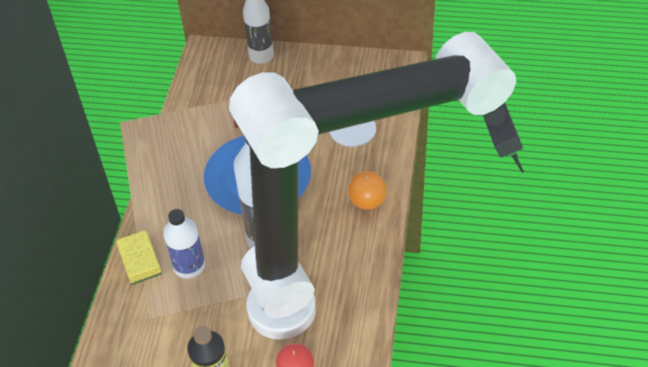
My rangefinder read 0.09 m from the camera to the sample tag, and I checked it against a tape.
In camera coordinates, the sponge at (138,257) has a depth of 1.89 m.
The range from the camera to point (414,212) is 2.76 m.
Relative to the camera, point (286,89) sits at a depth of 1.43 m.
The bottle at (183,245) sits 1.8 m from the camera.
